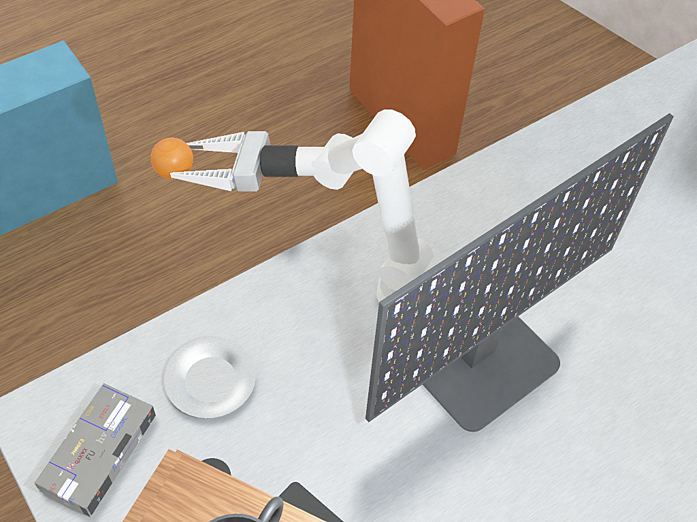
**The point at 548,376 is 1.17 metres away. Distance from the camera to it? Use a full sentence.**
The distance between the lens and the point at 548,376 is 1.17 metres.

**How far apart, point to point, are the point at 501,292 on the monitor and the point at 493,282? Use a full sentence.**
Taking depth into account, the point at 501,292 on the monitor and the point at 493,282 are 0.04 metres apart.

